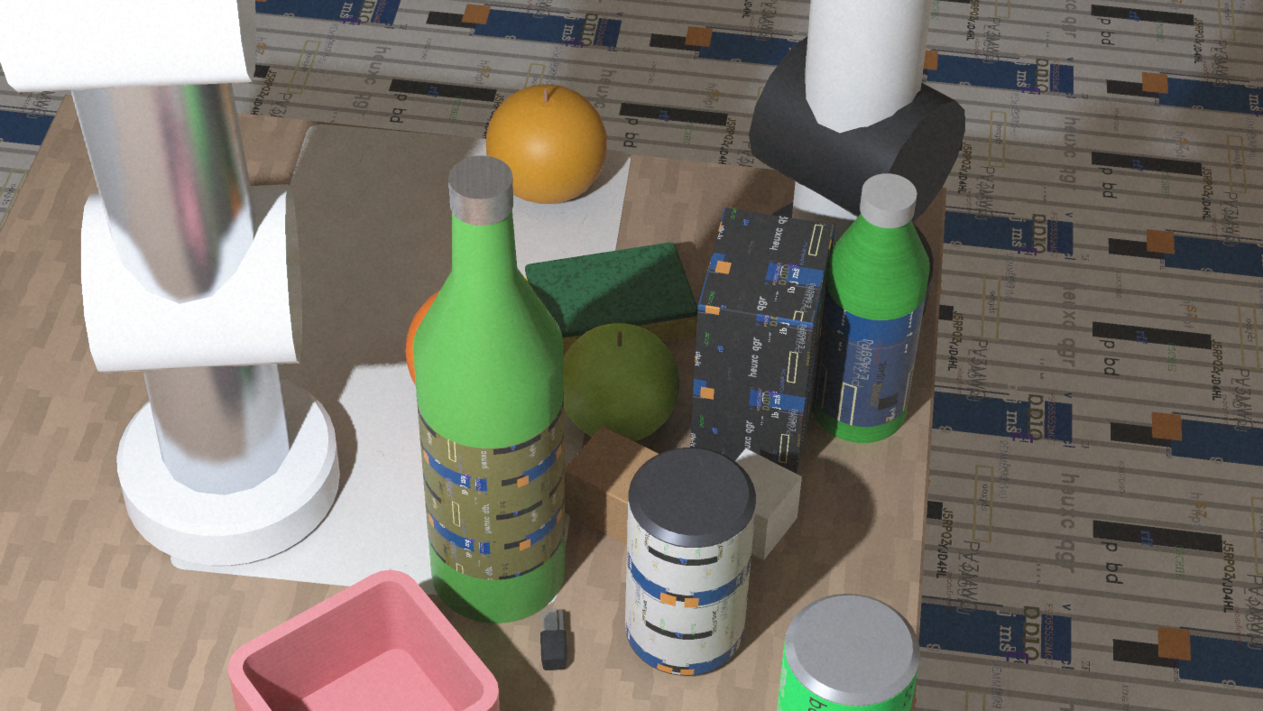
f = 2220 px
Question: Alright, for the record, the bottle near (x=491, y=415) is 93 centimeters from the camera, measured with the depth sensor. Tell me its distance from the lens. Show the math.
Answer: Depth: about 93.0 cm (from the question)
So the depth is 93.0 cm.
